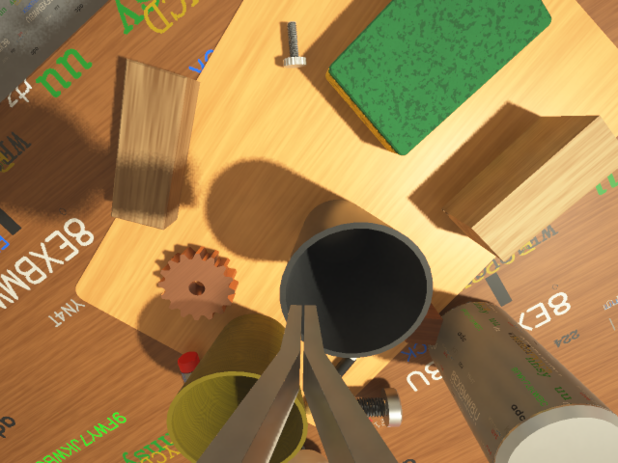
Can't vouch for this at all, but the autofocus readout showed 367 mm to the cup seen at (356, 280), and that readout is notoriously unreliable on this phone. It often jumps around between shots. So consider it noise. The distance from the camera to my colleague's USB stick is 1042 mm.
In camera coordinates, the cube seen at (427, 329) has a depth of 248 mm.
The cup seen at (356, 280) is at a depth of 225 mm.
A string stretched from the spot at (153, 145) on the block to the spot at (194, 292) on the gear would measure 112 mm.
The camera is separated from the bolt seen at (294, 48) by 196 mm.
